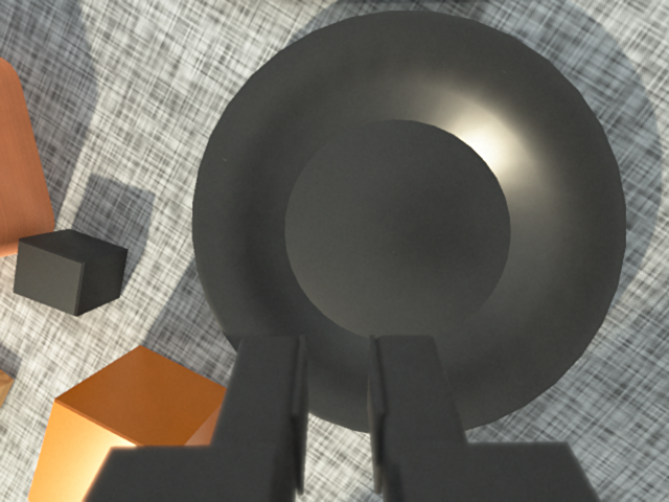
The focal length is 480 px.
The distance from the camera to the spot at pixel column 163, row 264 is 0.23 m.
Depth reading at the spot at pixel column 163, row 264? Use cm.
23 centimetres
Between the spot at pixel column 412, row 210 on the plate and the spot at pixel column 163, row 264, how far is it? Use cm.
12.1 centimetres
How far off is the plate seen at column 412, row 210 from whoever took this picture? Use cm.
19.6 centimetres
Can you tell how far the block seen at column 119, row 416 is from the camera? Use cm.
19.1 centimetres
